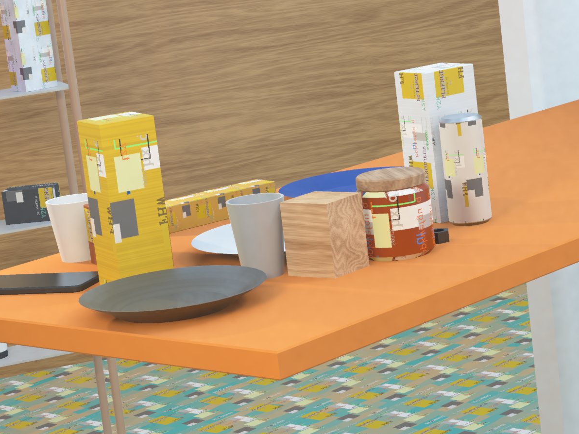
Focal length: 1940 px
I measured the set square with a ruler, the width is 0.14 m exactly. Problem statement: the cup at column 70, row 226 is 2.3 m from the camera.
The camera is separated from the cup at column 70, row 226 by 2.3 m.
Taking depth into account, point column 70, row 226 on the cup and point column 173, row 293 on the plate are 0.28 m apart.
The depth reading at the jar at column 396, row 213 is 2.09 m.
